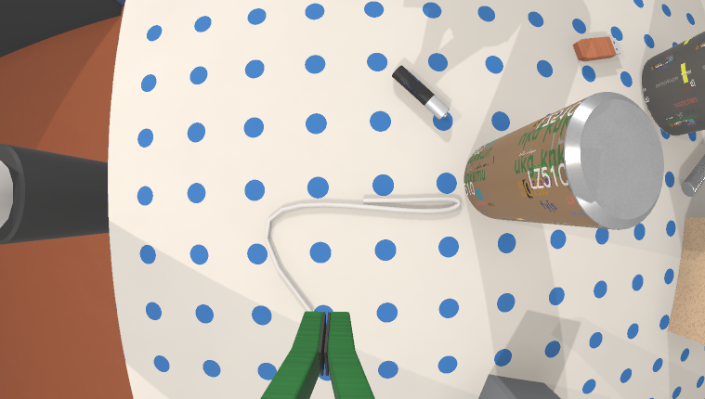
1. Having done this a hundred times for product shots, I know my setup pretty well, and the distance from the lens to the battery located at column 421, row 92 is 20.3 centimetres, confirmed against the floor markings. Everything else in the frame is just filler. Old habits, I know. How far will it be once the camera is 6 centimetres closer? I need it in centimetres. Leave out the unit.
14.3
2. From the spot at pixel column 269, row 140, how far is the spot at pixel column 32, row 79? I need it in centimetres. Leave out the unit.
119.4
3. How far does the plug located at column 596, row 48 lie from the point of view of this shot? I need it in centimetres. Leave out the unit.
20.5
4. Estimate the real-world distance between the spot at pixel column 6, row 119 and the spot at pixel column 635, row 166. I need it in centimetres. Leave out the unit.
144.6
